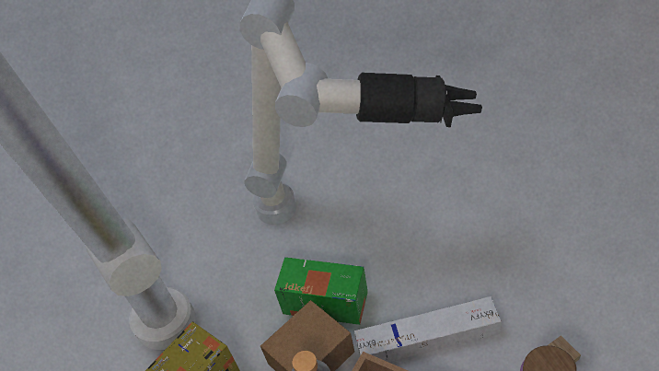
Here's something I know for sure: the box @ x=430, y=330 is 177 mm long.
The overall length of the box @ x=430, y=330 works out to 177 mm.
